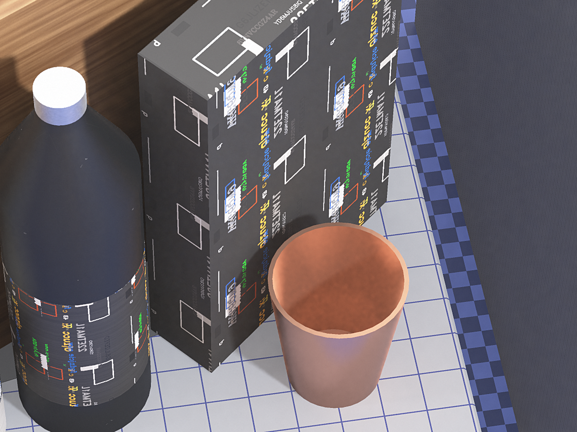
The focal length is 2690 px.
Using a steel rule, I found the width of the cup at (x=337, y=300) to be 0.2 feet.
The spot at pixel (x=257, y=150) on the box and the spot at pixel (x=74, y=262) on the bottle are 0.3 feet apart.
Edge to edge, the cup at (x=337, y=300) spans 0.2 feet.
